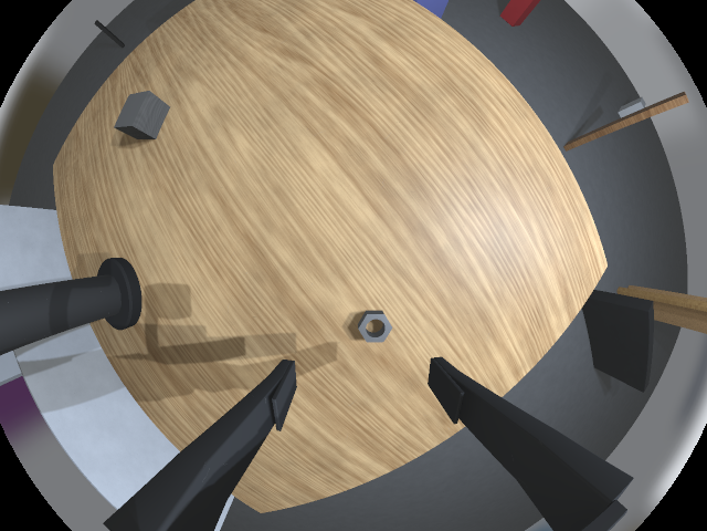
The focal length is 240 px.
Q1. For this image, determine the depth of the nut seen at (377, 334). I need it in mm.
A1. Around 207 millimetres.

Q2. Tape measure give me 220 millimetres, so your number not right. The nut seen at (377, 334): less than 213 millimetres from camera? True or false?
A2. False

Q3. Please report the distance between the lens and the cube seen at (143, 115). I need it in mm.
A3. 167 millimetres from the camera.

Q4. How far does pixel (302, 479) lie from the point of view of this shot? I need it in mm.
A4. The depth is 240 millimetres.

